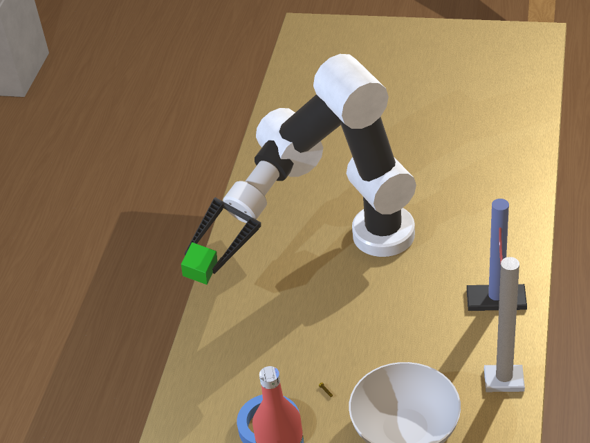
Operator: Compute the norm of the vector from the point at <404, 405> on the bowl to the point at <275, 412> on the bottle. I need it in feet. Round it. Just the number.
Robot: 1
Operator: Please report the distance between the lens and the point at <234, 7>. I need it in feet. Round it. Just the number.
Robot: 14
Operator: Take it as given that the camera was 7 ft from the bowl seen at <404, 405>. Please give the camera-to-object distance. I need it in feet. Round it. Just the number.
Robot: 7
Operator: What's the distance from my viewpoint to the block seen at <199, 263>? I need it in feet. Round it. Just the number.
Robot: 7
